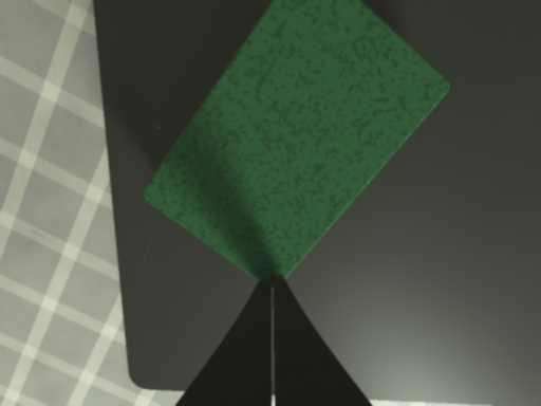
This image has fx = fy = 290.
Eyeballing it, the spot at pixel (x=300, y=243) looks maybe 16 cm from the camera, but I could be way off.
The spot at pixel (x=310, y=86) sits 11 cm from the camera.
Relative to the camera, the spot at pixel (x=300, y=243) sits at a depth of 12.4 cm.
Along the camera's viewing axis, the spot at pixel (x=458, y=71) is 13.2 cm out.
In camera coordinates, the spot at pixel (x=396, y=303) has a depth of 16 cm.
